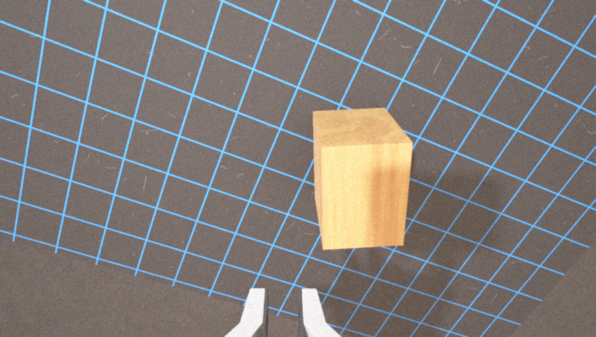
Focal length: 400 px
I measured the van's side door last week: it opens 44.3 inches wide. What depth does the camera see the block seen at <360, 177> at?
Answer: Roughly 10.9 inches.
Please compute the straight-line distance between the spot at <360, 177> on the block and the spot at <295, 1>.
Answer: Roughly 5.7 inches.
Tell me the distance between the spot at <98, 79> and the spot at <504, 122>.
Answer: Roughly 13.7 inches.
